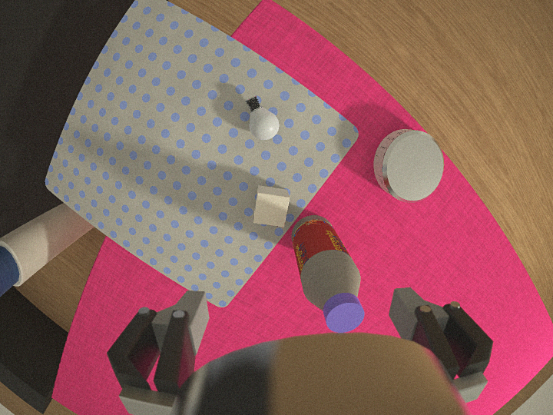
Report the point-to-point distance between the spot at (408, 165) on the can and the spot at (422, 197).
Approx. 4.3 centimetres

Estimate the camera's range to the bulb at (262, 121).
Approx. 27.4 centimetres

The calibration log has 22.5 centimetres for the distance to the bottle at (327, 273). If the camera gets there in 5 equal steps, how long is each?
4.5 centimetres

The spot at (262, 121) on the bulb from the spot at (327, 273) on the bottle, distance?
Approx. 15.8 centimetres

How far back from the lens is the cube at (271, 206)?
Approx. 29.7 centimetres

